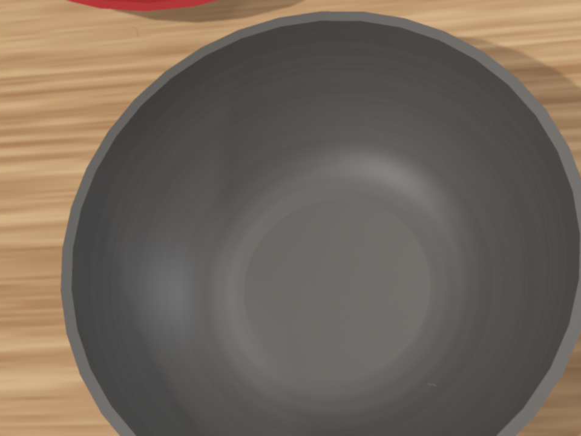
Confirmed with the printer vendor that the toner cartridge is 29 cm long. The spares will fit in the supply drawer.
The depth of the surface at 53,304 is 30.1 cm.
